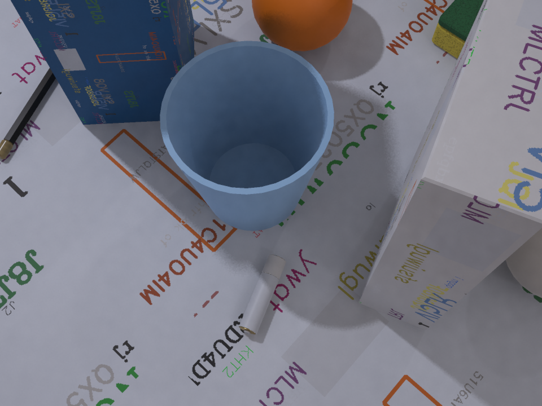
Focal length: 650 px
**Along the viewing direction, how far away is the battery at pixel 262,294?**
About 356 mm

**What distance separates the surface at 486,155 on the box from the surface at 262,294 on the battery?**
About 179 mm

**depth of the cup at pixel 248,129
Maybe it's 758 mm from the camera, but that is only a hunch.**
About 385 mm

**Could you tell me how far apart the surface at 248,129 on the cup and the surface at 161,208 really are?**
About 69 mm

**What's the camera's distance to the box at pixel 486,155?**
About 206 mm

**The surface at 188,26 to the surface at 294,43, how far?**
About 65 mm

